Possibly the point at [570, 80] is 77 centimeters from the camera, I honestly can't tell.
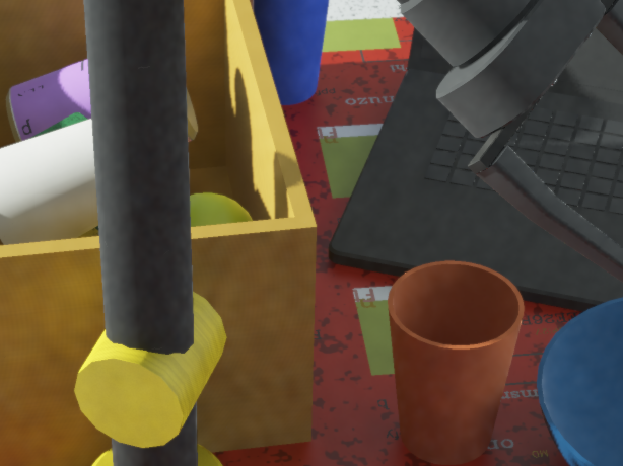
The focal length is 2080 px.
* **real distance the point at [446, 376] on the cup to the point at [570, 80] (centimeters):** 42
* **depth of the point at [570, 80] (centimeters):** 157
